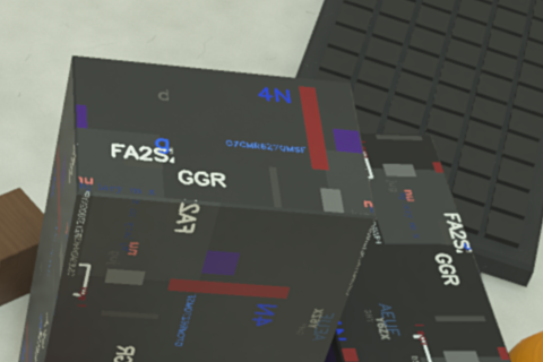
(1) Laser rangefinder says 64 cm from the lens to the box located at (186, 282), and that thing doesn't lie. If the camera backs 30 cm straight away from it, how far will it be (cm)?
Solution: 94
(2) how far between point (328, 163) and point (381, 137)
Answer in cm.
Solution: 17
